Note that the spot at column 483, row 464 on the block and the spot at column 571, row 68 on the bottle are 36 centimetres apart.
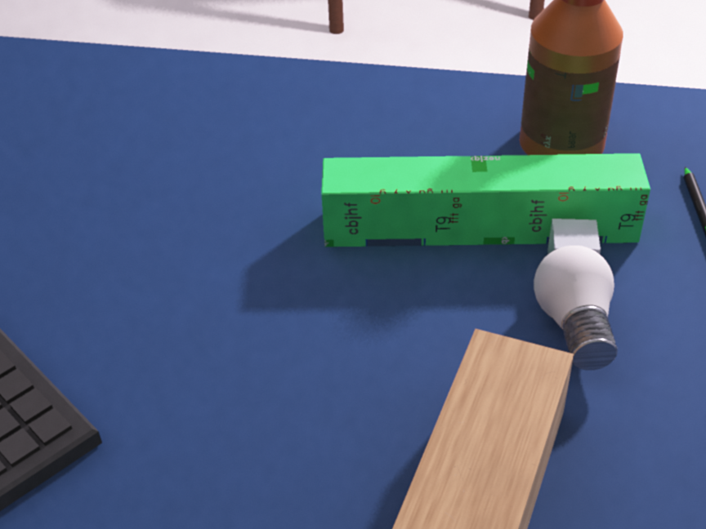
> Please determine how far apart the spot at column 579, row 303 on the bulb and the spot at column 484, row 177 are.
roughly 13.5 centimetres
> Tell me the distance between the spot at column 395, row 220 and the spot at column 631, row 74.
roughly 167.5 centimetres
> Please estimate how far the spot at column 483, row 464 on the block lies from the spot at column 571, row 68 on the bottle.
36 centimetres
